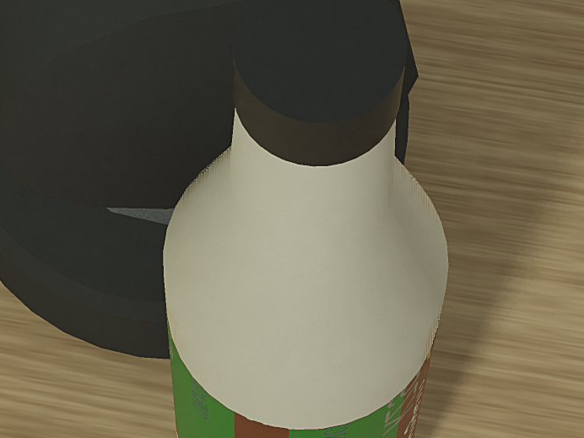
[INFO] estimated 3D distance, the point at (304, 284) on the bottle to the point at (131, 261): 15.3 centimeters.
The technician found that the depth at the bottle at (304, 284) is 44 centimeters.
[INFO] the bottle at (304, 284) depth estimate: 44 centimeters.
